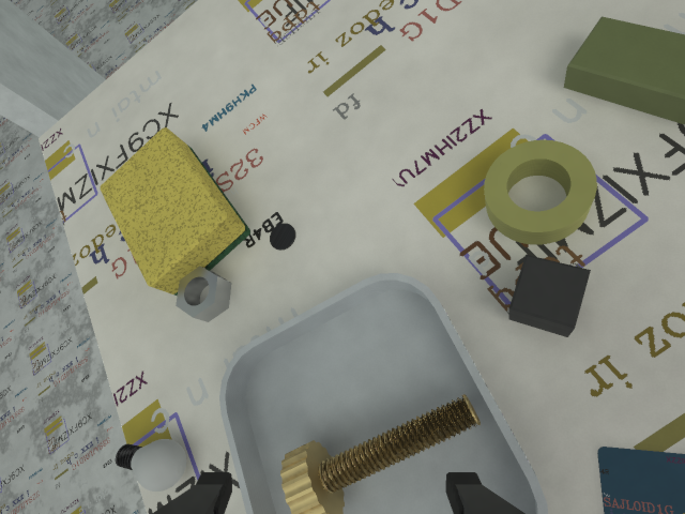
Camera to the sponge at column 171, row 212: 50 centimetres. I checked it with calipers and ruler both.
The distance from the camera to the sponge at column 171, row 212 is 50 centimetres.
